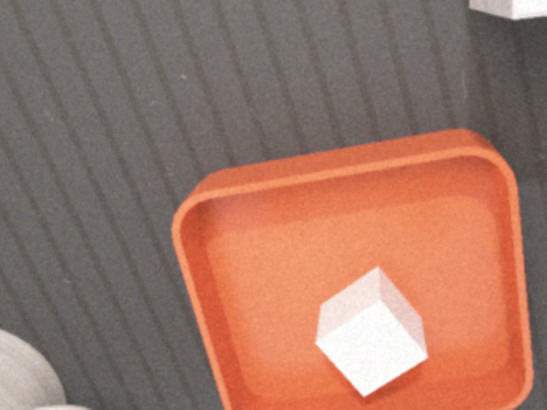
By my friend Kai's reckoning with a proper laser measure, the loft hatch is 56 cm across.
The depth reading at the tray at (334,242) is 22 cm.
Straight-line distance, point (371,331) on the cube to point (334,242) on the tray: 4 cm.
